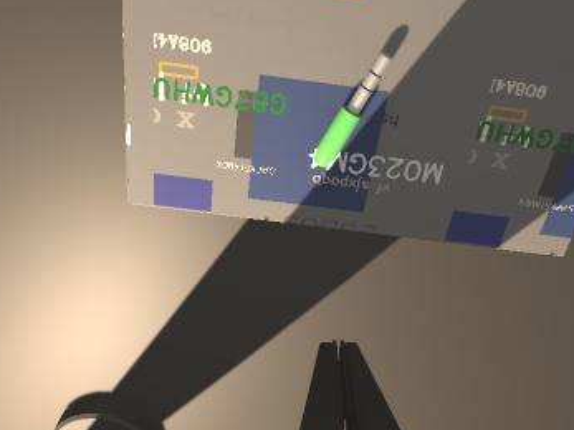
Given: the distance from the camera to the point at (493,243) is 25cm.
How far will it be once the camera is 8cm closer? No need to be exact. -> 17cm
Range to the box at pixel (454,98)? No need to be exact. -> 22cm
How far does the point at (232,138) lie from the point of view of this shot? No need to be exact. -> 23cm
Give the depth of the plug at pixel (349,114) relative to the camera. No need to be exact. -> 22cm
